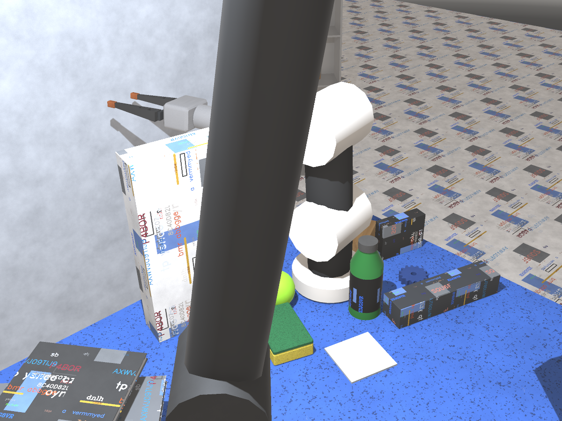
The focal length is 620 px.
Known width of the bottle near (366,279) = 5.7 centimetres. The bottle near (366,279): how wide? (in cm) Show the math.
Physical size: about 5.7 cm, as given
Answer: 5.7 cm
